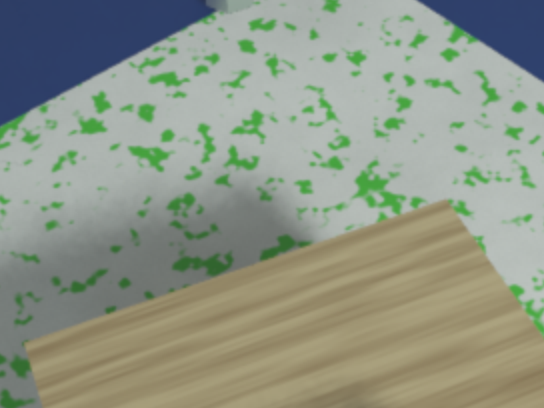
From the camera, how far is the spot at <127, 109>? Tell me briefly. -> 33 cm from the camera.
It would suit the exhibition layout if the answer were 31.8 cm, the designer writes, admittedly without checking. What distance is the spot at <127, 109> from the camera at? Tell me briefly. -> Depth: 33 cm.
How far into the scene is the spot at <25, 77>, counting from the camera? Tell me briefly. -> I'd estimate 34.3 cm.
